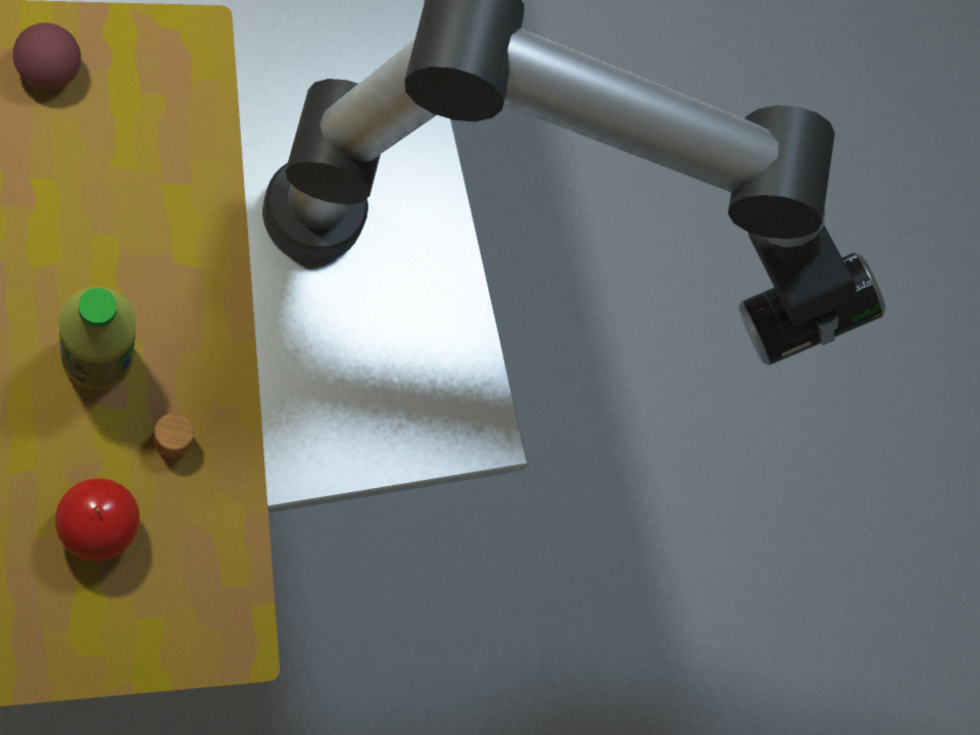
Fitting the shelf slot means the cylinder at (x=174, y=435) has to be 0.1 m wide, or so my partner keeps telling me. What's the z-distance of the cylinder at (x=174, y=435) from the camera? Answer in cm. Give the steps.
Physical span ≈ 3.3 cm
Edge pixels: (155, 431), (192, 439)
Span in pixels = √((192 − 155)² + (439 − 431)²) = 38 px
Focal length ≈ 1490 px
Distance = focal length × physical span / span in pixels = 1490 × 3.3 / 38 = 129.4 cm
